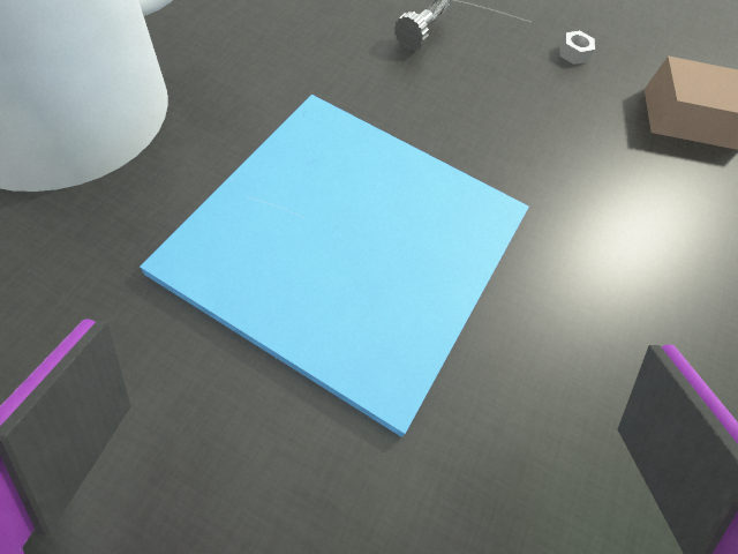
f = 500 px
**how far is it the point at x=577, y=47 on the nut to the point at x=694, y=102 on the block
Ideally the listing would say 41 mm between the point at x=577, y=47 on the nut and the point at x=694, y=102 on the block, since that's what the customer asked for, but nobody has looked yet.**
About 54 mm.

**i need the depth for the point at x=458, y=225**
About 166 mm.

